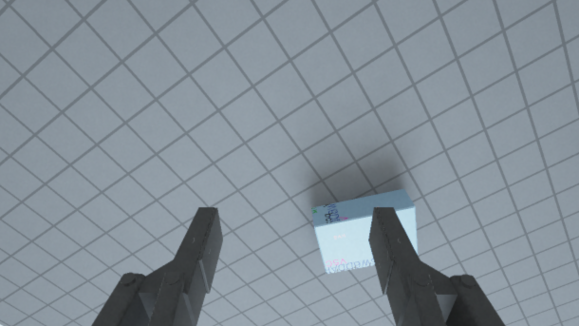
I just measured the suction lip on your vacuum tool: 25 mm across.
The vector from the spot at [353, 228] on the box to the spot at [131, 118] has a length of 159 mm.
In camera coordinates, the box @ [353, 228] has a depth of 213 mm.
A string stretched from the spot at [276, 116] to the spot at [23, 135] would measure 161 mm.
